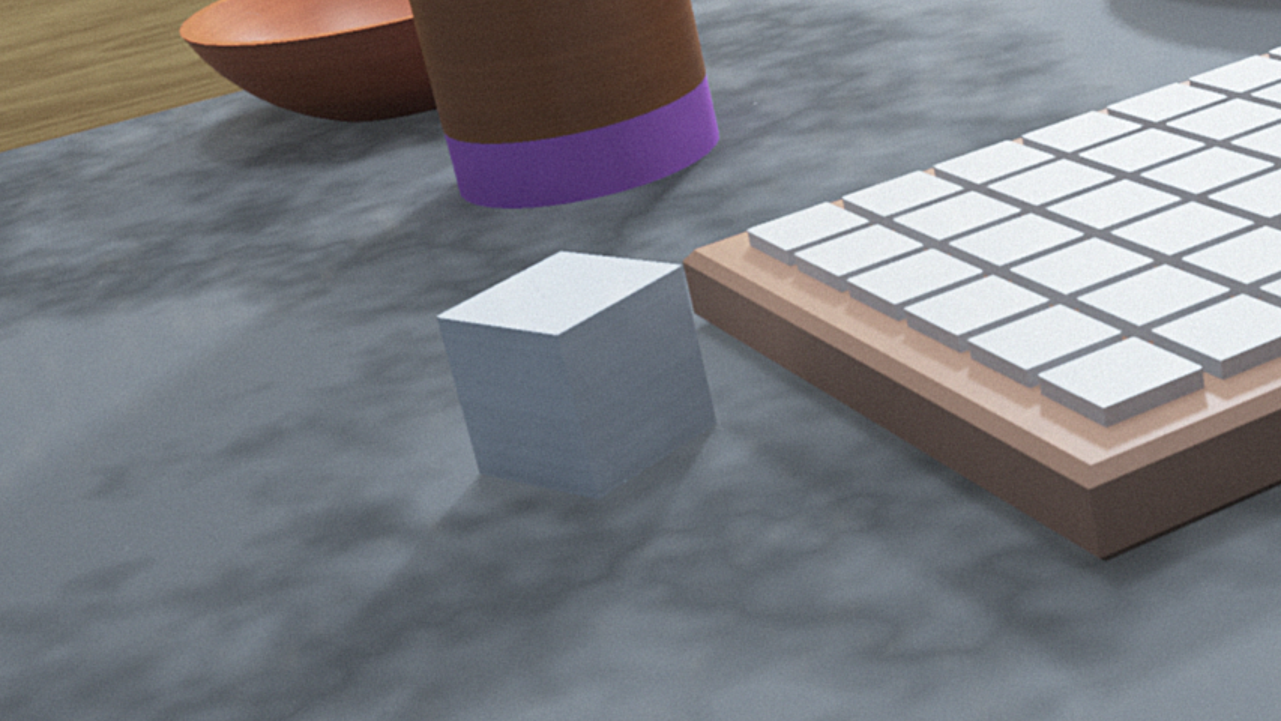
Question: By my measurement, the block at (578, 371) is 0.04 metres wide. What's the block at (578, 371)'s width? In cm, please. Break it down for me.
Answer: True size: about 4.0 cm, as given
Answer: 4.0 cm
